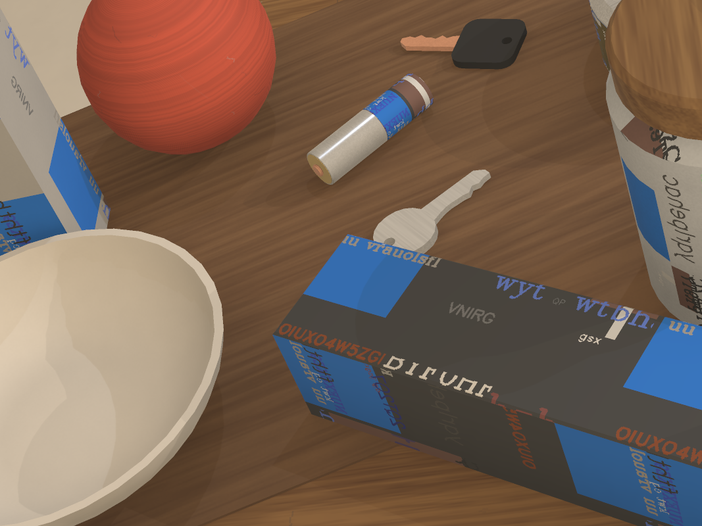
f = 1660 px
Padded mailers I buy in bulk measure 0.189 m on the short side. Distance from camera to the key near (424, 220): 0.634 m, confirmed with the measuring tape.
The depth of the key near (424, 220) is 0.634 m.
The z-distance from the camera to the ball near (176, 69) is 0.651 m.
